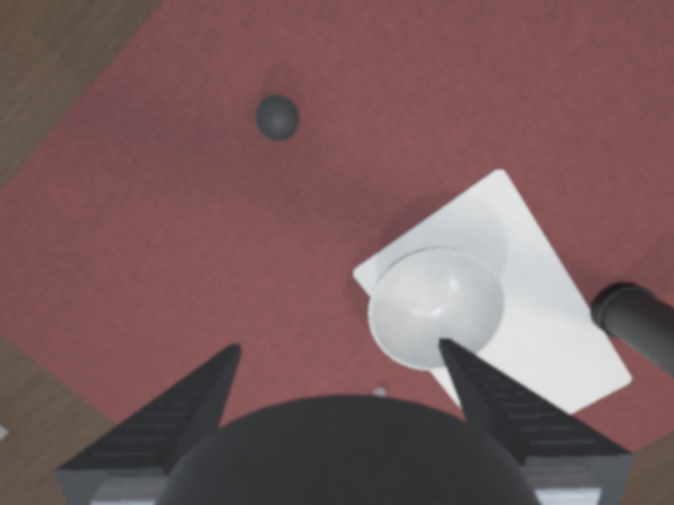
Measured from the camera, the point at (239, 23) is 39.7 centimeters away.
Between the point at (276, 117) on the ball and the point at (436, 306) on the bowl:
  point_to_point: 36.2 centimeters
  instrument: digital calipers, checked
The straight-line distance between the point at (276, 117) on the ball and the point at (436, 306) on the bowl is 36.2 centimeters.
